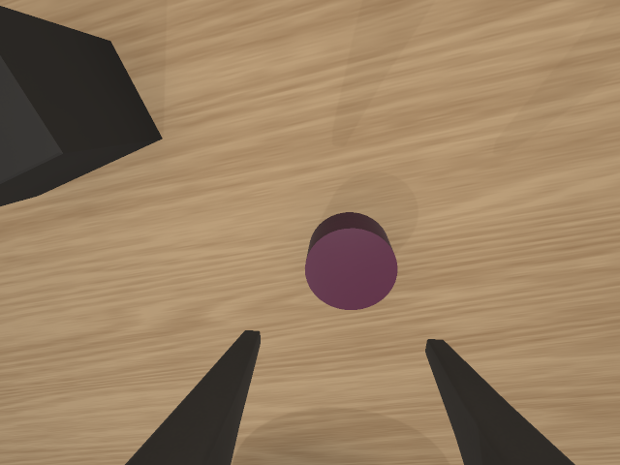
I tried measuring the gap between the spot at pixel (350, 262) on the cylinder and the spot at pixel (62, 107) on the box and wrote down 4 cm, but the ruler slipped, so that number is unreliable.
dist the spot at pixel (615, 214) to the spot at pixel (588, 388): 14 cm
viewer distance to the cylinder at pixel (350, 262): 18 cm
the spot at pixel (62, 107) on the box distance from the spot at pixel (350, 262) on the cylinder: 15 cm
